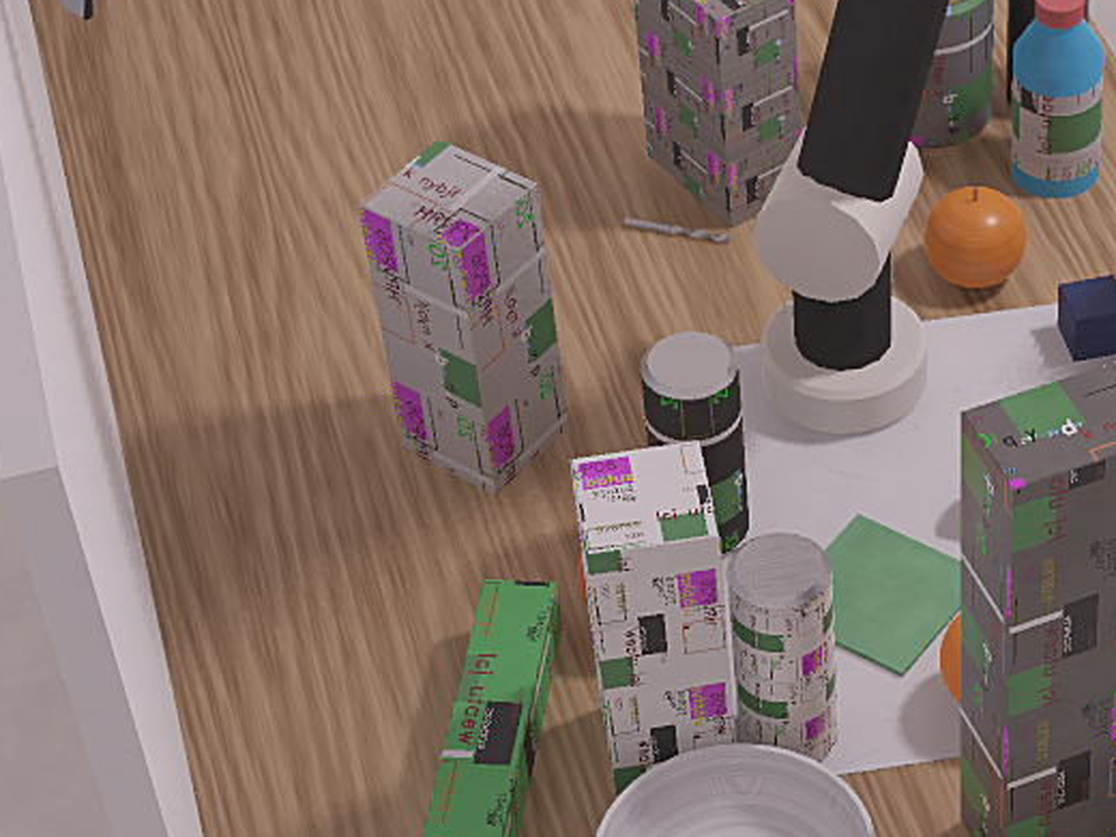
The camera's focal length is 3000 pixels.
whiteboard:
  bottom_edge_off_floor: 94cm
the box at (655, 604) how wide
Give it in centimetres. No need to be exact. 6
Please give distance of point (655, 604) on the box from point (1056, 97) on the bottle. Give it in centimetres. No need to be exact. 53
